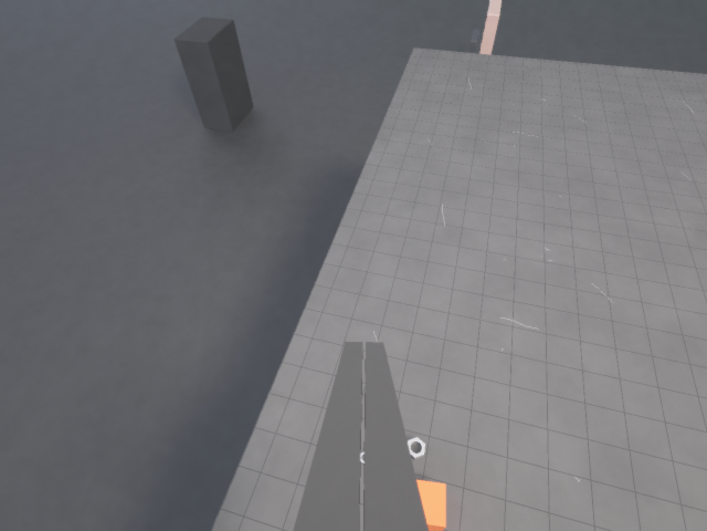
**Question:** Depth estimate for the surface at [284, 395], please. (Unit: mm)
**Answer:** It's roughly 426 millimetres from the lens.

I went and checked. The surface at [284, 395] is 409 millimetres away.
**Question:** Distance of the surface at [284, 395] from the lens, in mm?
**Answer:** The depth is 409 millimetres.

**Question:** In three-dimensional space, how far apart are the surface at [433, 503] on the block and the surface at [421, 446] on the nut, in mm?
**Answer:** 54 millimetres

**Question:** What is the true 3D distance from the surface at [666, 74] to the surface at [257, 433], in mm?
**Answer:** It comes to 962 millimetres.

